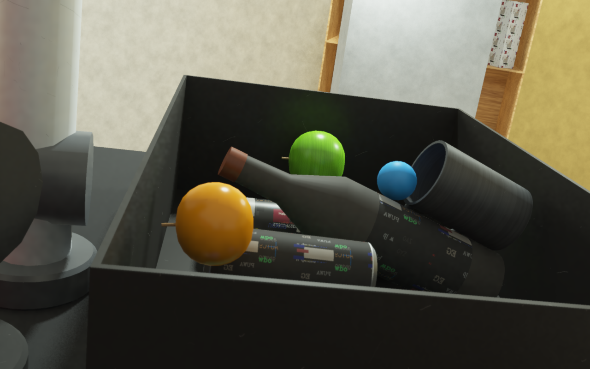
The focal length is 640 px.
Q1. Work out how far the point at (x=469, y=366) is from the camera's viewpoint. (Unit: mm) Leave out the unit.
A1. 356

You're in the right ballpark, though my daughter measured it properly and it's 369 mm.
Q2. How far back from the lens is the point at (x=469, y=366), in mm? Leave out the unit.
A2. 369

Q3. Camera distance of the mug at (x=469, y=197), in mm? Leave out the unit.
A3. 642

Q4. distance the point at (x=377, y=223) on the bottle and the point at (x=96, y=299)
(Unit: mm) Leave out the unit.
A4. 352

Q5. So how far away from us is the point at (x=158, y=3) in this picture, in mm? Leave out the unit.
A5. 3308

